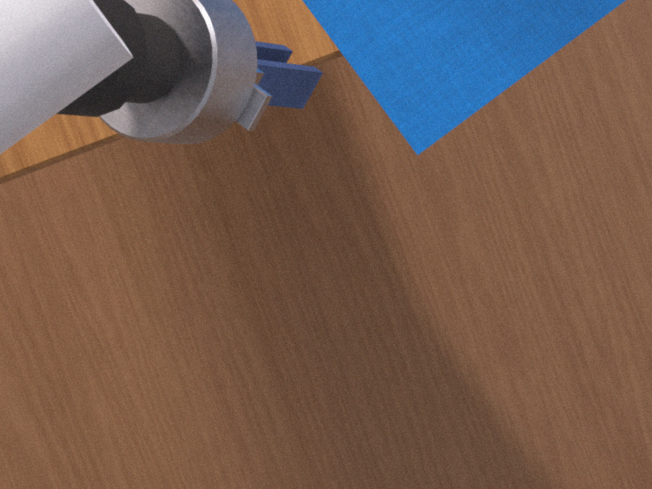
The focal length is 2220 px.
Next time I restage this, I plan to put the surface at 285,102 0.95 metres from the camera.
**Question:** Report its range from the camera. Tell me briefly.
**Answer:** Looks like 1.206 metres.

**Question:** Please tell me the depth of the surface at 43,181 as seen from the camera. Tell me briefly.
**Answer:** Around 2.084 metres.

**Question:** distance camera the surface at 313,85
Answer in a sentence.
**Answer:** The surface at 313,85 sits about 1.219 metres away.

